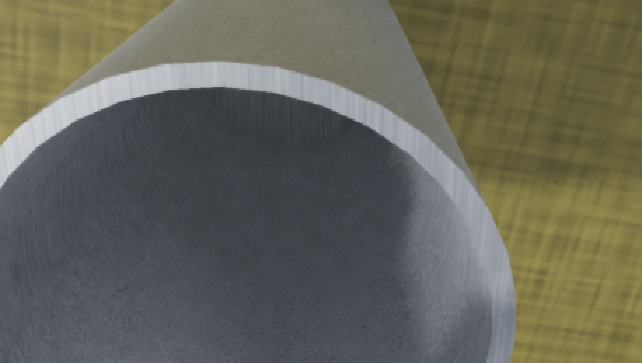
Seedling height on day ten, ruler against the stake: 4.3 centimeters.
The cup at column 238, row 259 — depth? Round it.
18 centimeters
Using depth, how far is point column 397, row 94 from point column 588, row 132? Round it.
12 centimeters
